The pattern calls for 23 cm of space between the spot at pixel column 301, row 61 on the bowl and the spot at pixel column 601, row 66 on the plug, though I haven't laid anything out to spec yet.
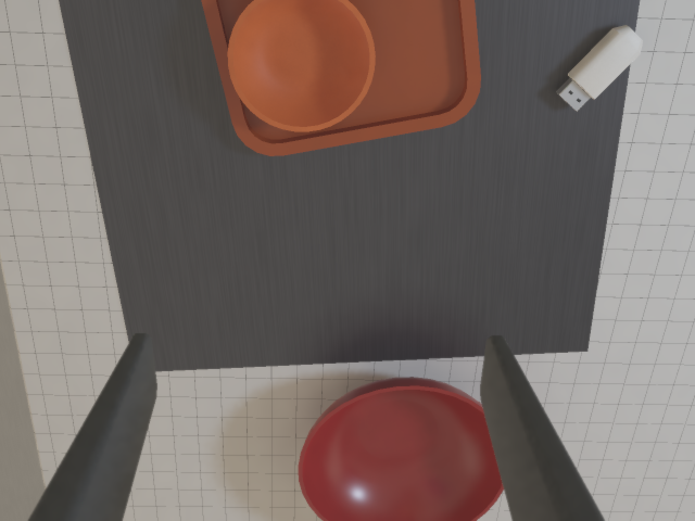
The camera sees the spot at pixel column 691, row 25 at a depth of 43 cm.
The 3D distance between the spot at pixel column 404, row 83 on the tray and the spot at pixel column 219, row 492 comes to 35 cm.
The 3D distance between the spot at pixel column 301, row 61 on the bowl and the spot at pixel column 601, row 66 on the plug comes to 17 cm.
